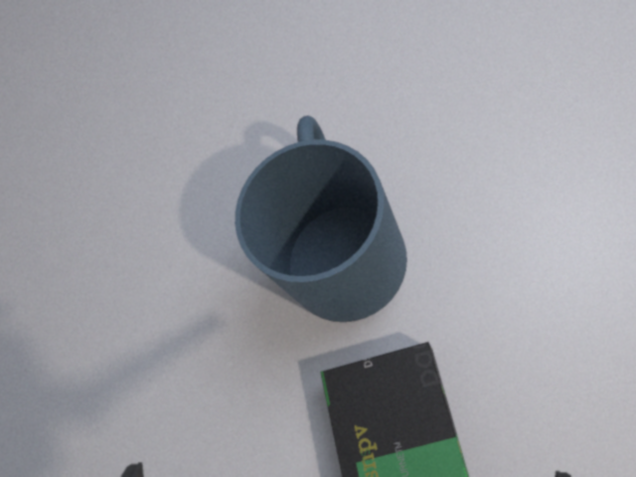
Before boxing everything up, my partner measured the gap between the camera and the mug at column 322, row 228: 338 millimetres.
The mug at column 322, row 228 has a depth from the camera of 338 millimetres.
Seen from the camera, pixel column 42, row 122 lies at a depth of 429 millimetres.
